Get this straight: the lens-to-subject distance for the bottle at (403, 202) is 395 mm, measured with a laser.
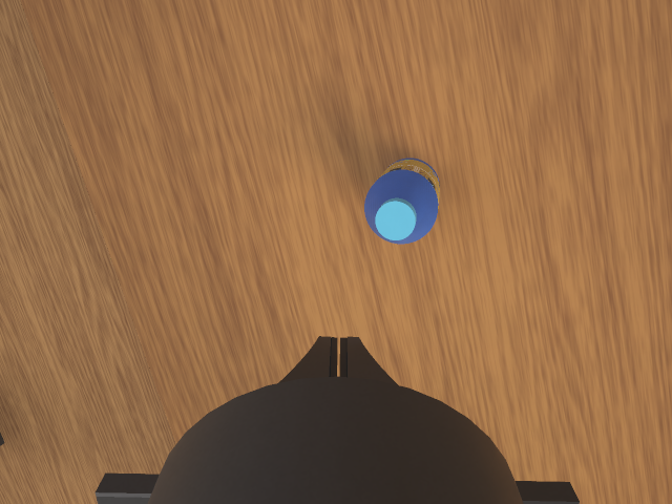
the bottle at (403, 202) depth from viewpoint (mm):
395
